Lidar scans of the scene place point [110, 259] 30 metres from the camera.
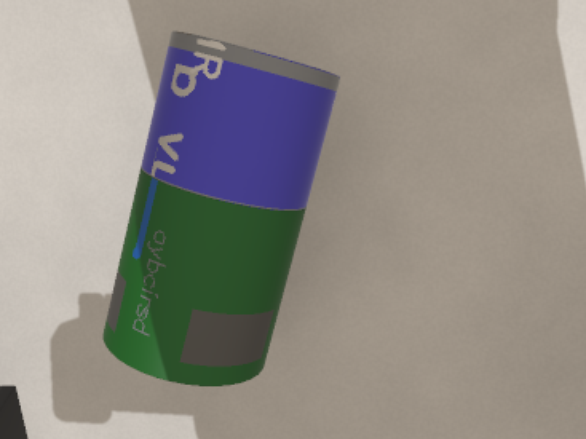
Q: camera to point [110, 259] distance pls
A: That 30 metres doesn't fit this picture. I'd estimate 0.155 metres.
